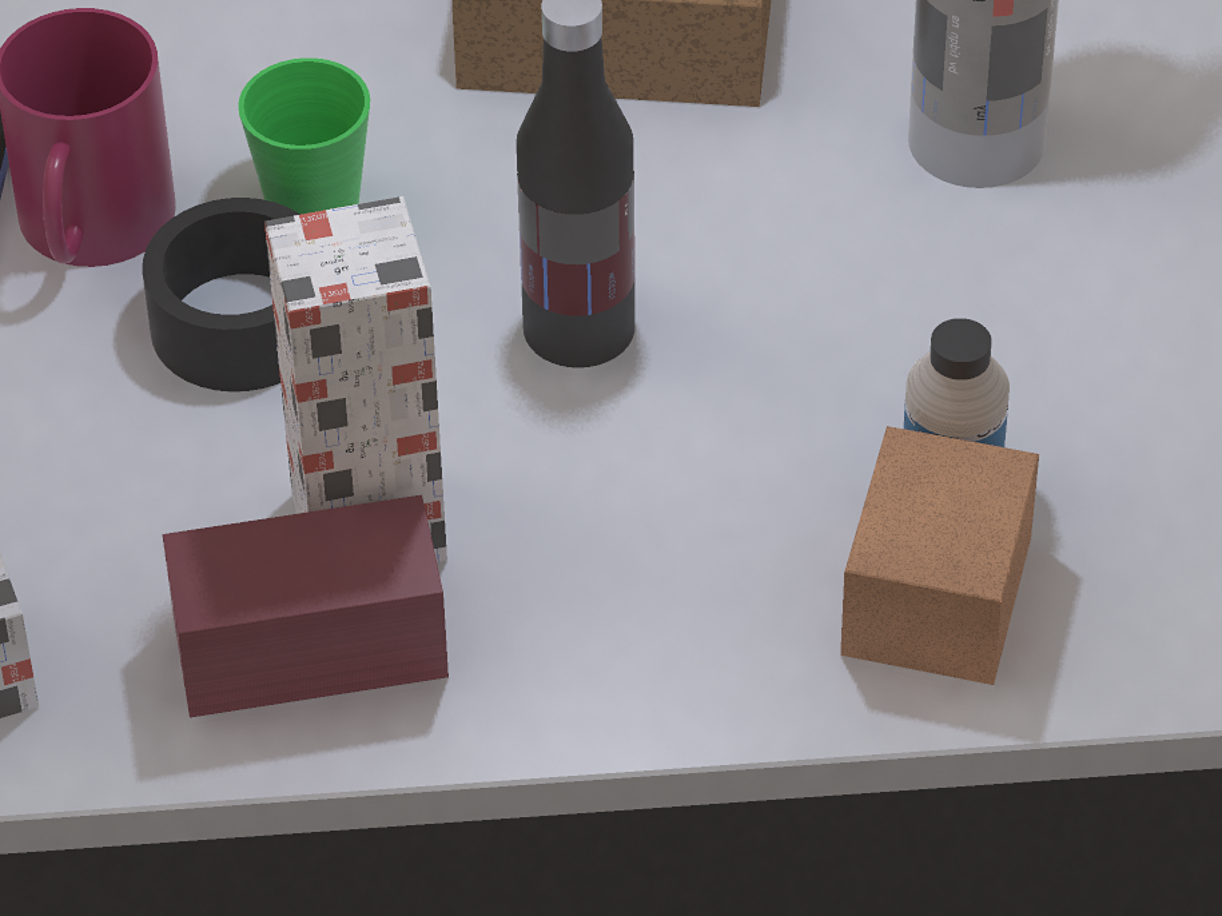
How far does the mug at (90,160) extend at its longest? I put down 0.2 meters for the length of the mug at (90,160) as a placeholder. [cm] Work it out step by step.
Distance ~ 226.6 cm
Edge pixels: (68, 10), (104, 264)
Apparent size = sqrt((104 - 68)**2 + (264 - 10)**2) = 257 px
Focal length ~ 4190 px
Actual size = distance * apparent size / focal length = 226.6 * 257 / 4190 = 13.9 cm
